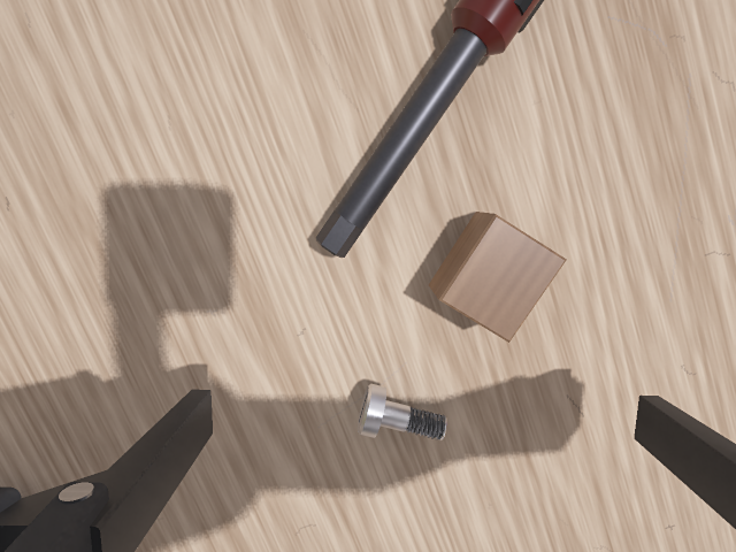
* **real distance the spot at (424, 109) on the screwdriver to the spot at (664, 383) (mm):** 114
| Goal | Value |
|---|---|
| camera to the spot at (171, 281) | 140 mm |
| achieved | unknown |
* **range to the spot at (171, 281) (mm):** 137
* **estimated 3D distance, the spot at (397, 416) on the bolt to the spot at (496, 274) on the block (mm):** 52
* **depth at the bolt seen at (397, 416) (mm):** 133
